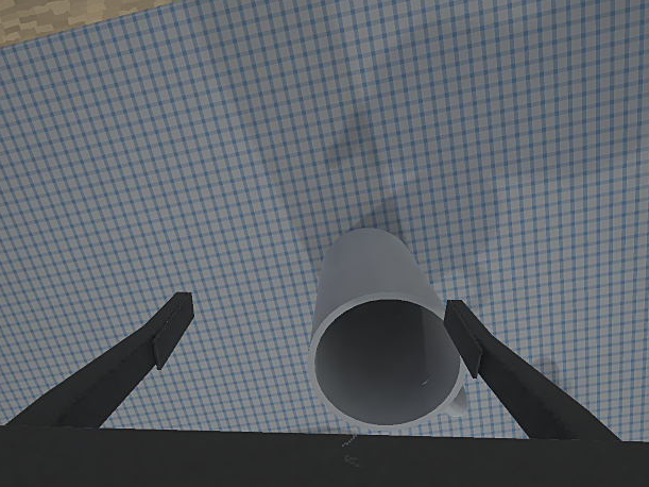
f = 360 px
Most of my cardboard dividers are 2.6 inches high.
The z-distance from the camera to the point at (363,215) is 10 inches.
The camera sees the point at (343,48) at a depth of 9 inches.
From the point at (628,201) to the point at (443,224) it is 5 inches.
